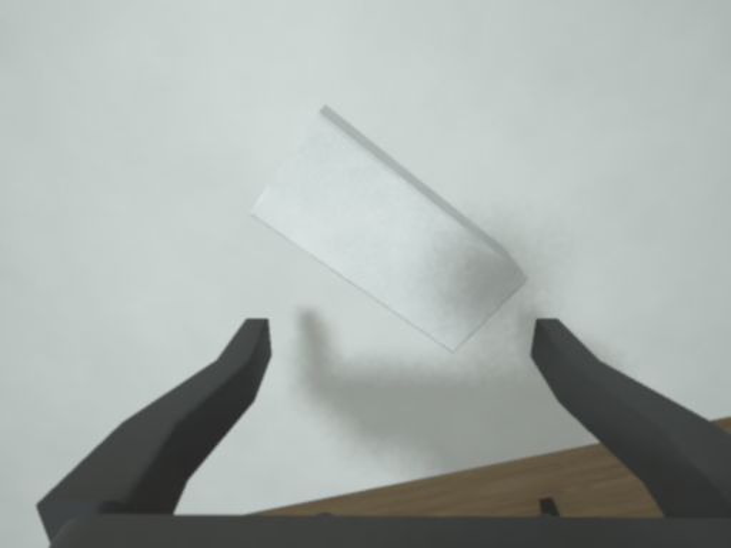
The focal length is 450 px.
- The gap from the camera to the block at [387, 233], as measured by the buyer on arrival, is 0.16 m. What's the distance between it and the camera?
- 0.16 m
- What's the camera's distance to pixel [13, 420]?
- 0.238 m
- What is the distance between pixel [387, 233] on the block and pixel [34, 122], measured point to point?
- 0.145 m
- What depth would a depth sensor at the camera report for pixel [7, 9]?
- 0.16 m
